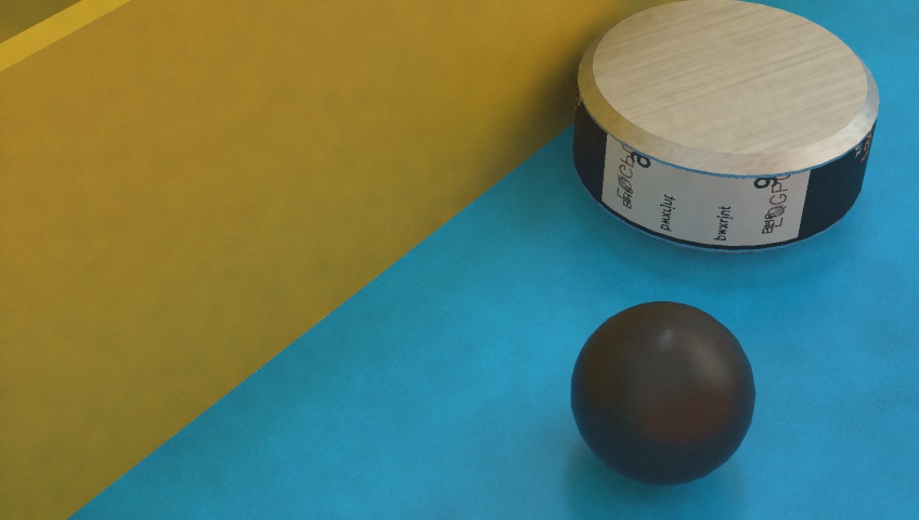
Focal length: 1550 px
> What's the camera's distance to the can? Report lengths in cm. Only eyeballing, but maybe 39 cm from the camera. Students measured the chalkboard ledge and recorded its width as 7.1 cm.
41.8 cm.
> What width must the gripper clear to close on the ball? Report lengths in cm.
4.1 cm.
